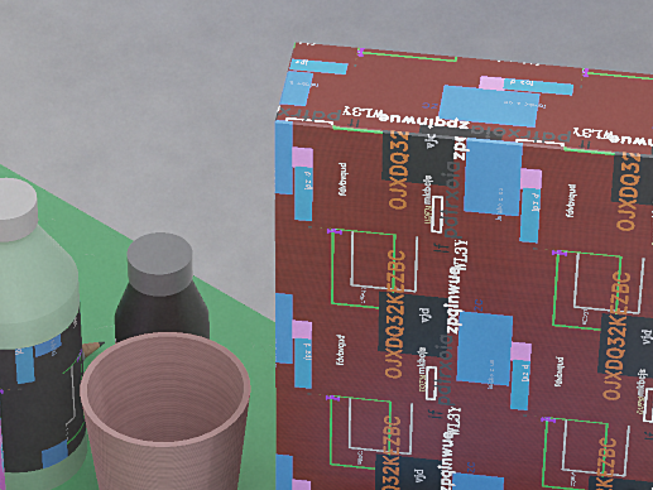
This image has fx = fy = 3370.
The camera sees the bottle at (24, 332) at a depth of 1.5 meters.
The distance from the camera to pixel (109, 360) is 1.5 meters.
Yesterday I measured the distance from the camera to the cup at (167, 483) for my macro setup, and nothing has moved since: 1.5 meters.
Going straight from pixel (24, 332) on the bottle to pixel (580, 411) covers 0.3 meters.
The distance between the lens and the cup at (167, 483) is 1.5 meters.
